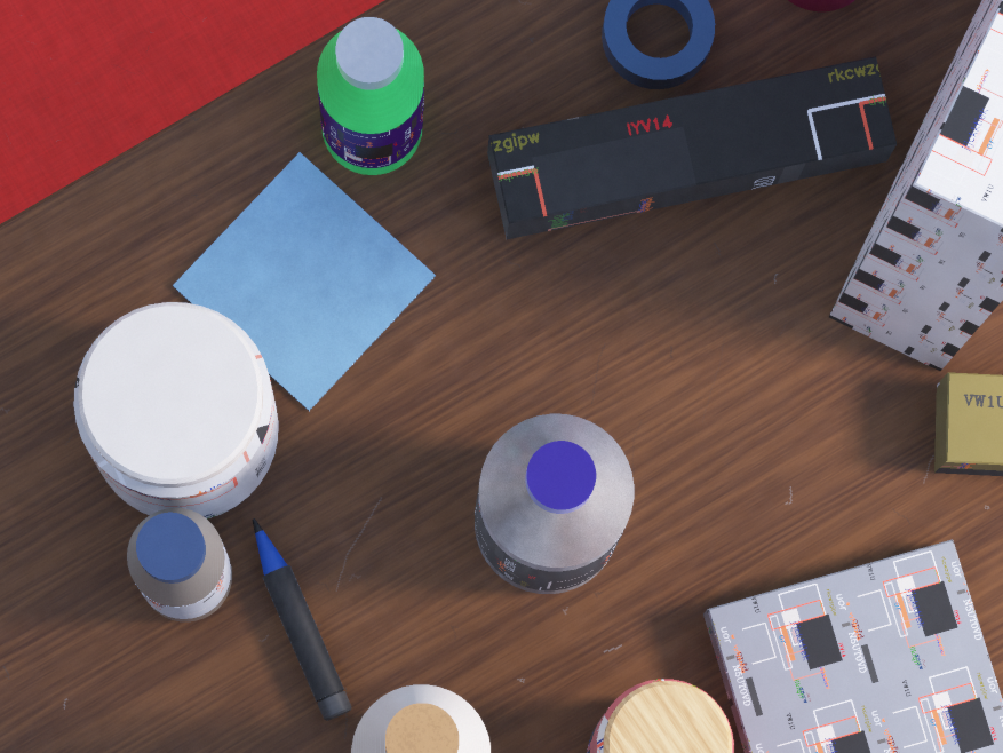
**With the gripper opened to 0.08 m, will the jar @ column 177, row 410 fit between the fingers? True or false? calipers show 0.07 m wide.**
True.

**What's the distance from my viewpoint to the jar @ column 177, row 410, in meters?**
1.28 m.

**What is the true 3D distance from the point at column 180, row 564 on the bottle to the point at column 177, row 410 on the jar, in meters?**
0.06 m.

